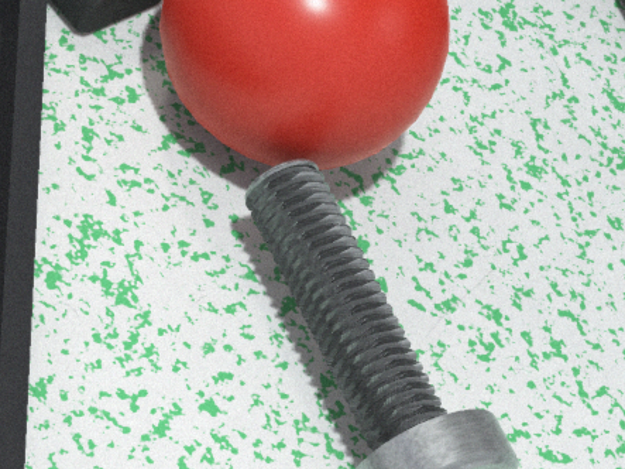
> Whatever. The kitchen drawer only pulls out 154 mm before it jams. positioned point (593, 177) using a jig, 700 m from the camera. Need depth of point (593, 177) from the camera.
That 700 m doesn't fit this picture. I'd estimate 702 mm.
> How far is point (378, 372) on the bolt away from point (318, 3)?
87 mm
